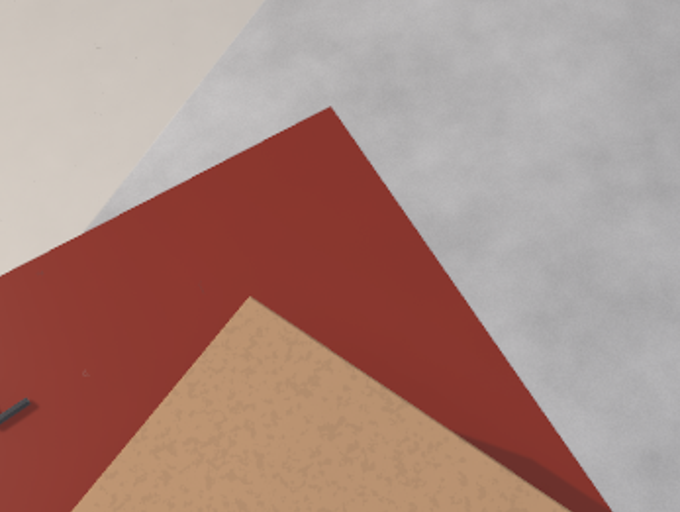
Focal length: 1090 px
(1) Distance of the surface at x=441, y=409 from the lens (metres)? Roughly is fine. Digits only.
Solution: 0.42
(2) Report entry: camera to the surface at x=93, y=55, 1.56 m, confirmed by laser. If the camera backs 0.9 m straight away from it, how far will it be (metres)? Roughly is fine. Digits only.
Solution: 2.46
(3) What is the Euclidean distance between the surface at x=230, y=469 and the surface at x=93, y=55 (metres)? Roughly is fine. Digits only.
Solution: 1.33
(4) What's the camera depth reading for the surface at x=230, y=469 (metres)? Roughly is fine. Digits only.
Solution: 0.32
